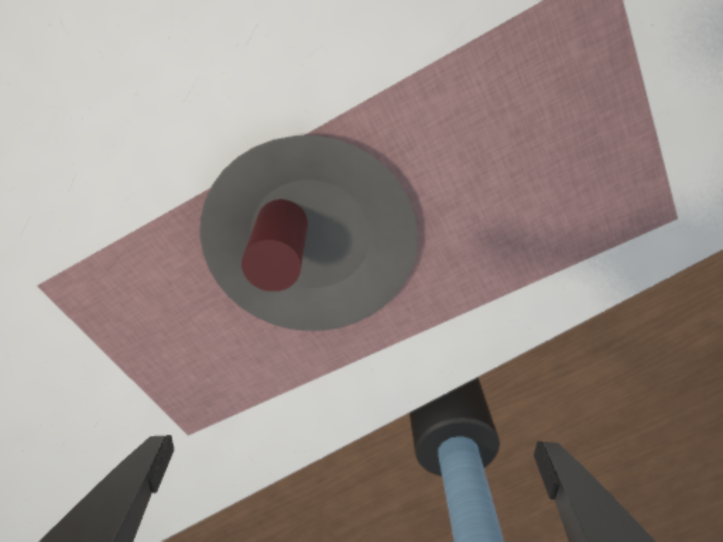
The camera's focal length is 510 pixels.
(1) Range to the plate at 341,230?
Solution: About 431 millimeters.
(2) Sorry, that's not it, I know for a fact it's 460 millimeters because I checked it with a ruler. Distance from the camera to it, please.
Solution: I'll go with the given 460 millimeters.
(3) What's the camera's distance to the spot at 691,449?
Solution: 1857 millimeters from the camera.
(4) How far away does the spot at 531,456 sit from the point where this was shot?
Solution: Depth: 1853 millimeters.
